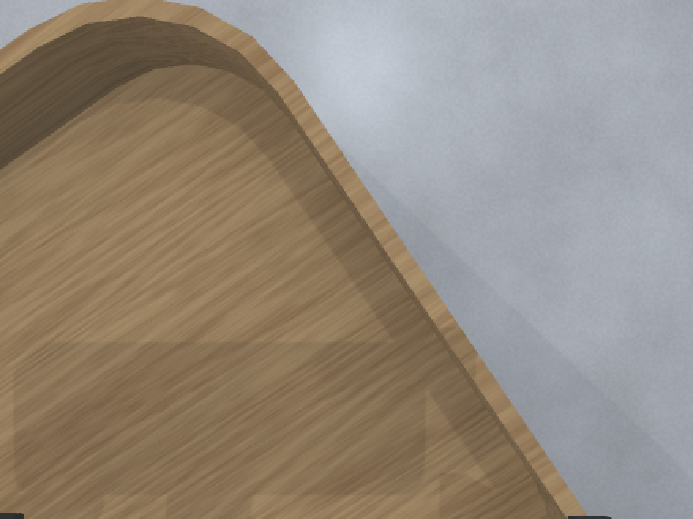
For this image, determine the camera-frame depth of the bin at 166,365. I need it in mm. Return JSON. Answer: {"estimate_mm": 263}
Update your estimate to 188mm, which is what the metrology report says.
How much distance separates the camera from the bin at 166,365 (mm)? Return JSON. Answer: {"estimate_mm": 188}
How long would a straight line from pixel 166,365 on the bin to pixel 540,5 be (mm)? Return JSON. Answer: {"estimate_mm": 104}
